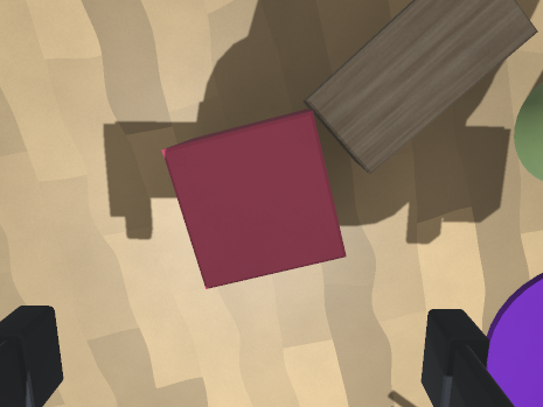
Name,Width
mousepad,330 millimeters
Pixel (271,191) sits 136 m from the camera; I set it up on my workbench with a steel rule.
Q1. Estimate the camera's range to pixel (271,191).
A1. 136 m can't be right. It looks like about 136 millimeters.

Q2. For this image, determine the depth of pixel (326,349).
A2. 202 millimeters

